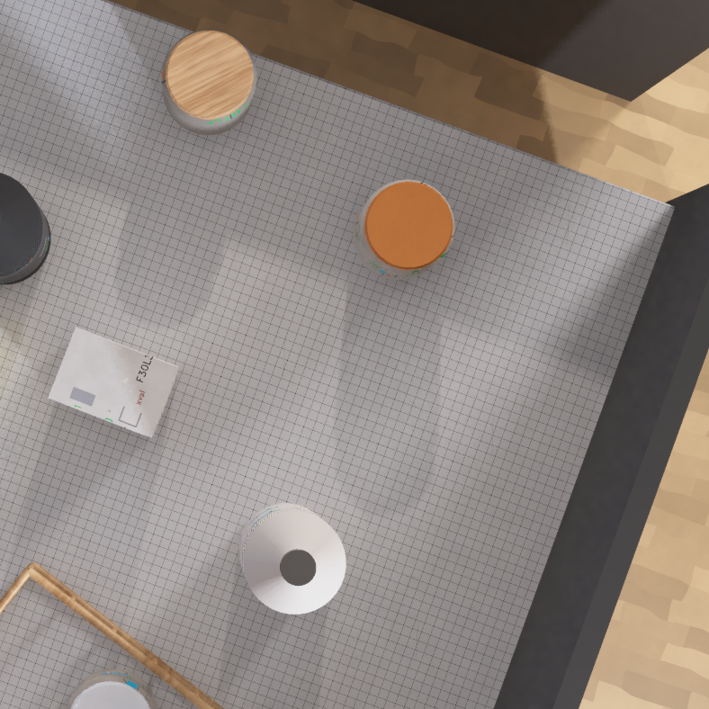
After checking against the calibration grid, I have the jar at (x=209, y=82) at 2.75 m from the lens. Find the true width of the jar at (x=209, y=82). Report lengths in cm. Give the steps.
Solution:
Distance ≈ 275.0 cm (given)
Edge pixels: (162, 82), (255, 82)
Size in pixels = 255 - 162 = 93 px
Focal length ≈ 2890 px
Physical size = distance × size in pixels / focal length = 275.0 × 93 / 2890 = 8.8 cm
